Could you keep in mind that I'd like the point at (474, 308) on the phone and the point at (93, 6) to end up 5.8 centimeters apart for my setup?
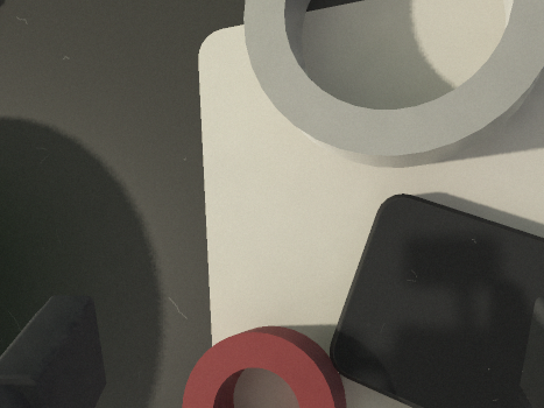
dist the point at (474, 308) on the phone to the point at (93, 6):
20.7 centimeters
